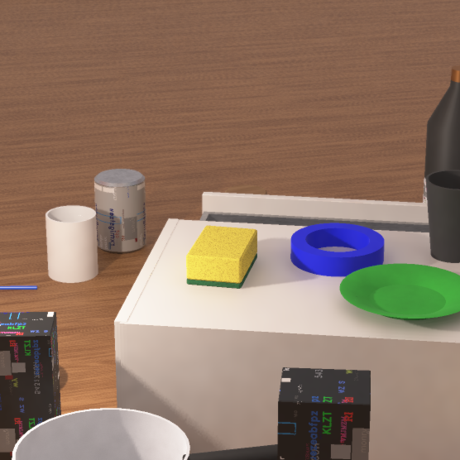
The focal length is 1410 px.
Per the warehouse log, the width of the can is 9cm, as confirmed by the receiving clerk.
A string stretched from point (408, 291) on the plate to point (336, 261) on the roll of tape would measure 12cm.
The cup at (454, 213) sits 208cm from the camera.
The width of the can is 9cm.
